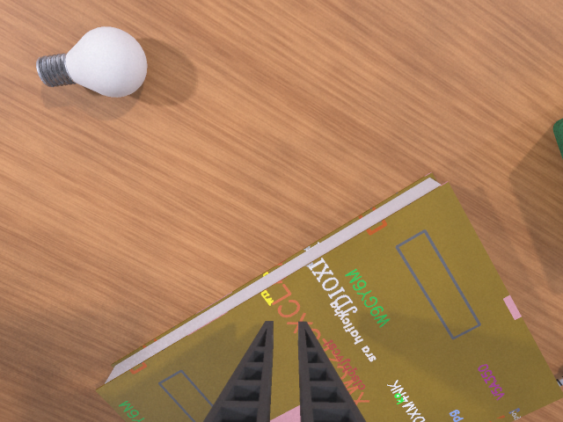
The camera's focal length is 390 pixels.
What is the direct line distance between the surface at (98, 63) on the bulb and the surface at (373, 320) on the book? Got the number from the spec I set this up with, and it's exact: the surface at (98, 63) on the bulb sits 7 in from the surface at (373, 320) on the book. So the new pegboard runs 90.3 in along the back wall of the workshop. That's given as 7 in.
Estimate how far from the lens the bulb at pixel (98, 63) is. The depth is 6.4 in.
